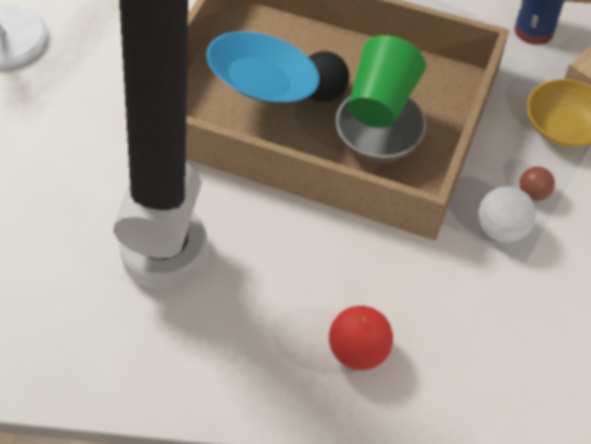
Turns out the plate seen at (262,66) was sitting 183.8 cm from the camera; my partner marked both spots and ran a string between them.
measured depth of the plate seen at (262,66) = 183.8 cm
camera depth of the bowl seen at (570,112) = 190.3 cm
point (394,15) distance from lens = 193.5 cm
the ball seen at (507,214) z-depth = 167.8 cm
